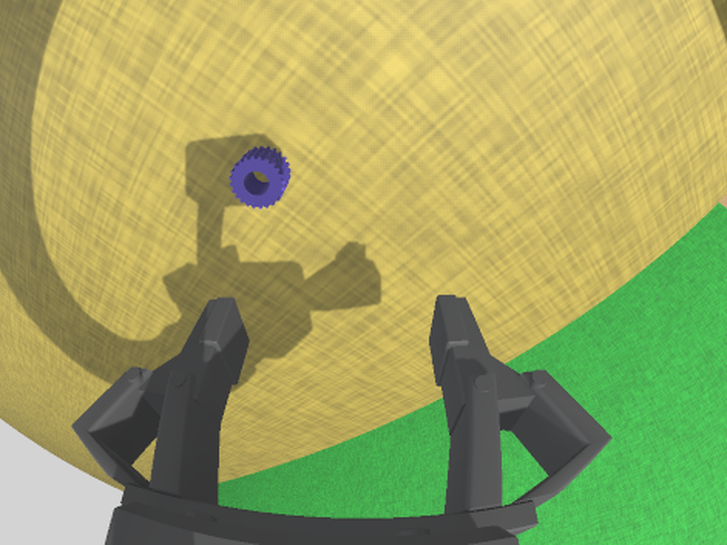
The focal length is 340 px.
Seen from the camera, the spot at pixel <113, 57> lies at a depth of 115 millimeters.
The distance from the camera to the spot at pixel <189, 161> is 155 millimeters.
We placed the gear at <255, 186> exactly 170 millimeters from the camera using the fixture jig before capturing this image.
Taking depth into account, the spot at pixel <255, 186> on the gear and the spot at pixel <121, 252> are 129 millimeters apart.
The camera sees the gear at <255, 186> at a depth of 170 millimeters.
